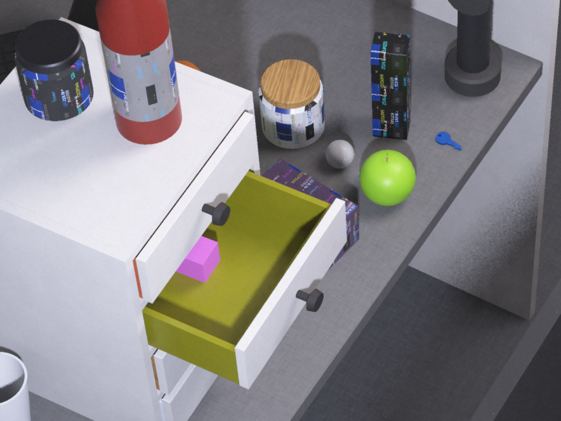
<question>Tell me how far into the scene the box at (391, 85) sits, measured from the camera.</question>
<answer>About 2.68 meters from the camera.</answer>
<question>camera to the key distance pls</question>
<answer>Roughly 2.76 meters.</answer>
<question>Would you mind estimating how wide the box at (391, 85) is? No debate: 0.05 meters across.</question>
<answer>It's 0.05 meters.</answer>
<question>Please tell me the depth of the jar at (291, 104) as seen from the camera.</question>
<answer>2.52 meters.</answer>
